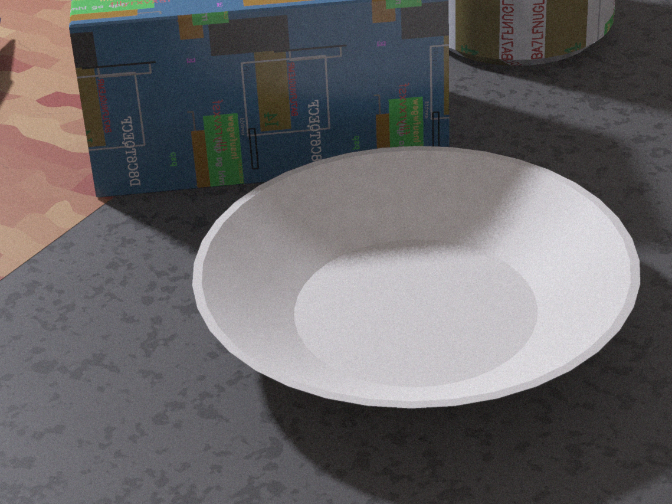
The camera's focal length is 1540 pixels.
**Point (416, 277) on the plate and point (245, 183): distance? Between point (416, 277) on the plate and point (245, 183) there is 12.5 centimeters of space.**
Taking depth into account, point (416, 277) on the plate and point (245, 183) are 12.5 centimeters apart.

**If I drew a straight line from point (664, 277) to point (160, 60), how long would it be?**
The 3D distance between point (664, 277) and point (160, 60) comes to 26.1 centimeters.

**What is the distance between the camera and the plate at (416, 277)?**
Seen from the camera, the plate at (416, 277) lies at a depth of 71.1 centimeters.

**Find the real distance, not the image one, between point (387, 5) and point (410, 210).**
In the real scene, point (387, 5) and point (410, 210) are separated by 10 centimeters, point to point.

